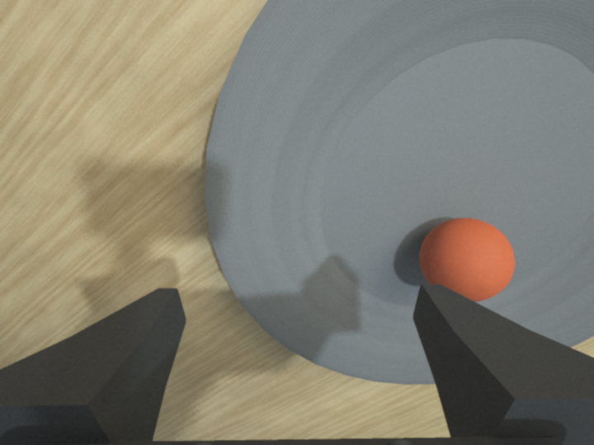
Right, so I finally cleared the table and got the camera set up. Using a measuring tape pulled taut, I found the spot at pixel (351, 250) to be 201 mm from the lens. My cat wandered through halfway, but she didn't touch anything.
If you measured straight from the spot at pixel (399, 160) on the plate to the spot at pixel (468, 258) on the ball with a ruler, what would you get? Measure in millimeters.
approx. 63 mm
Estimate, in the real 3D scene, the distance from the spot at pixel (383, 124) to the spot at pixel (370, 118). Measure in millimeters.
approx. 8 mm
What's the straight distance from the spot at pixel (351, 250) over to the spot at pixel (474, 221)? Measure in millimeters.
approx. 73 mm
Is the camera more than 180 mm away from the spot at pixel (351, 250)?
yes
